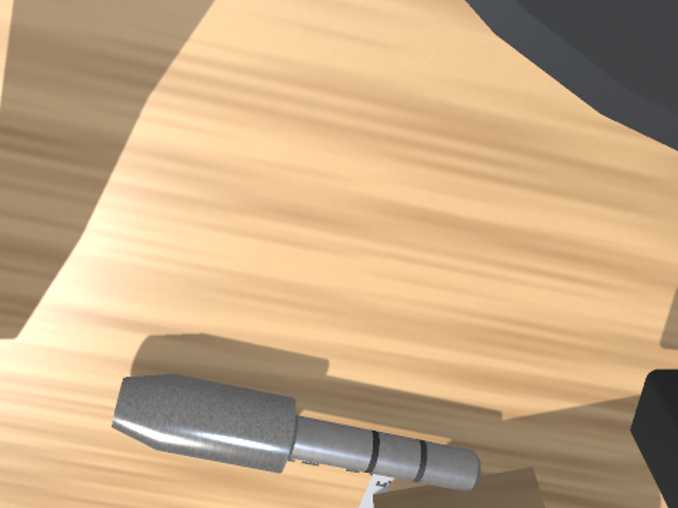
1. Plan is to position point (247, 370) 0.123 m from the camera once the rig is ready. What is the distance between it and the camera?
0.119 m
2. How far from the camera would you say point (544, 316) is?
0.115 m
